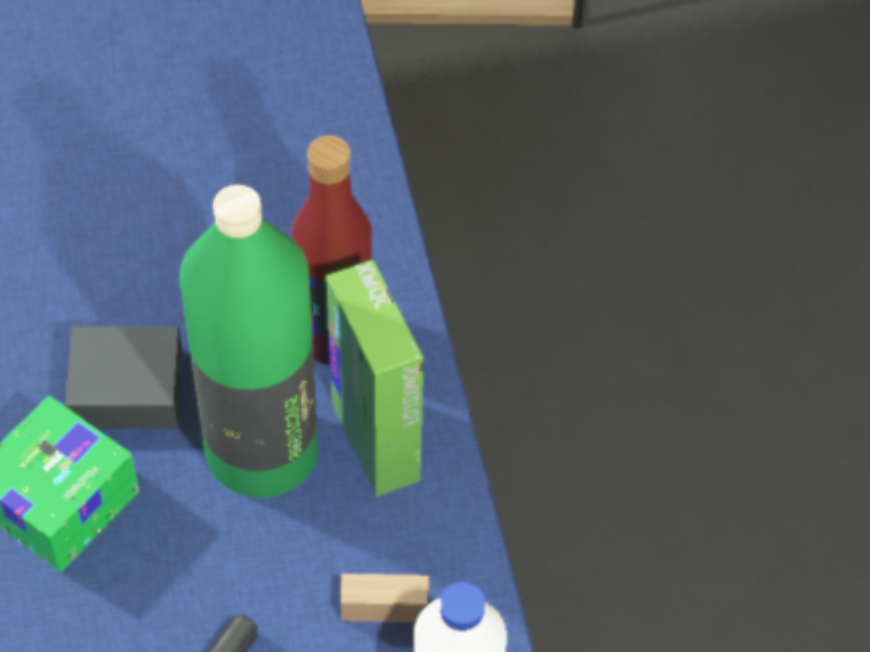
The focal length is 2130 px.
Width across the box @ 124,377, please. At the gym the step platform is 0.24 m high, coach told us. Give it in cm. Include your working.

Distance ~ 165.3 cm
Edge pixels: (68, 377), (180, 377)
Size in the image = 180 - 68 = 112 px
Real size = distance * size in the image / focal length = 165.3 * 112 / 2130 = 8.7 cm
